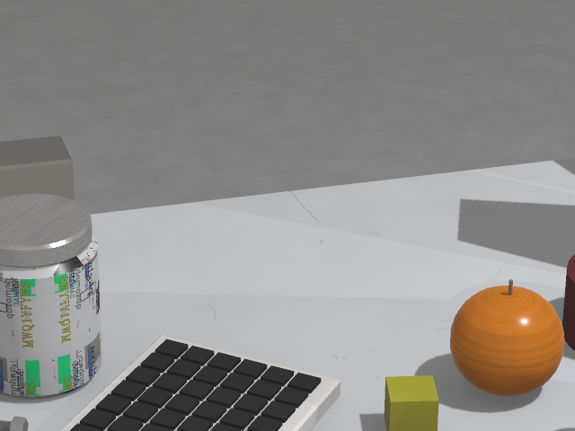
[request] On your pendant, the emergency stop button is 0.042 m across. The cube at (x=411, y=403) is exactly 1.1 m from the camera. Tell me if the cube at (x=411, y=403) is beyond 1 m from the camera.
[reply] yes
